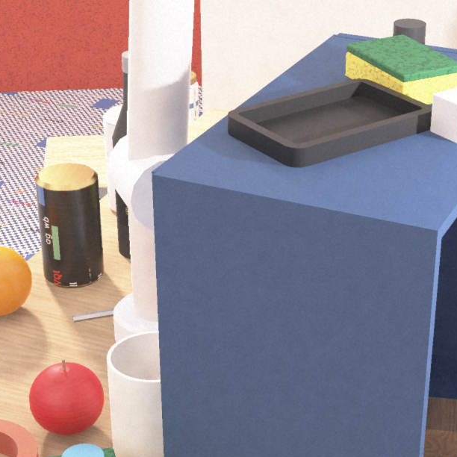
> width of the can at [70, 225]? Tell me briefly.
Something like 6.4 cm.
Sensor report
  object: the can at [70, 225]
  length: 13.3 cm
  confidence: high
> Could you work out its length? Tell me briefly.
13.3 cm.
